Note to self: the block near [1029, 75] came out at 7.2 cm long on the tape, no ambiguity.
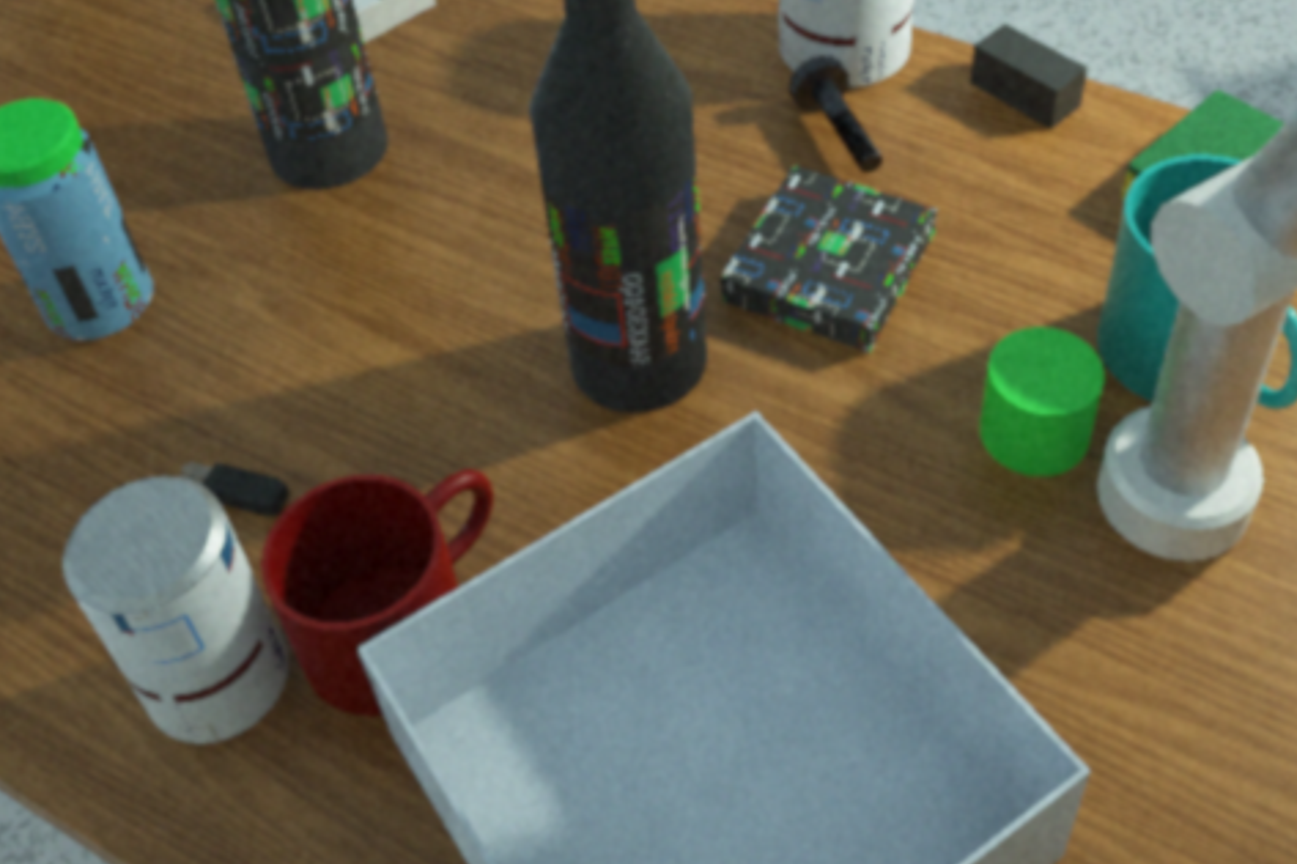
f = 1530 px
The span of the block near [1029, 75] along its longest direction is 7.2 cm.
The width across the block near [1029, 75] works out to 4.1 cm.
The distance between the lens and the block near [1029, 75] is 90.9 cm.
